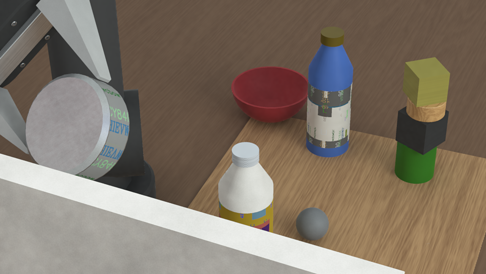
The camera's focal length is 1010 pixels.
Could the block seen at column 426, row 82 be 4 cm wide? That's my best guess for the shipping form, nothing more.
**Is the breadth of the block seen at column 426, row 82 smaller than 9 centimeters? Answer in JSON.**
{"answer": true}

